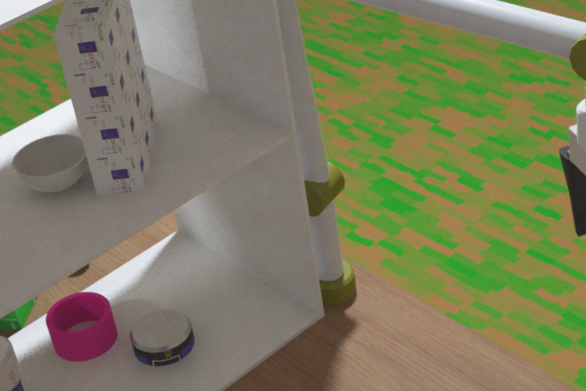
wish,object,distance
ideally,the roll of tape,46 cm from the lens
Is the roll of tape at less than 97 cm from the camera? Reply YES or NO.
NO

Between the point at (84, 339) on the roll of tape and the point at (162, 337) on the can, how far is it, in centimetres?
11

